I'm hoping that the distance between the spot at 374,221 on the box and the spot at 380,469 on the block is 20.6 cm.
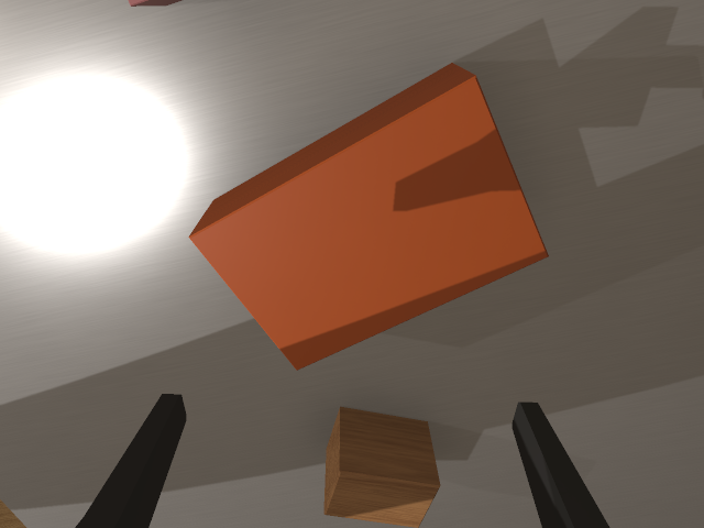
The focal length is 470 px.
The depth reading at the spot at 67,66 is 23 cm.
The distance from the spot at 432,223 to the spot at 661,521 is 39.4 cm.
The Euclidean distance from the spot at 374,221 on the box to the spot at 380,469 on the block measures 17.4 cm.
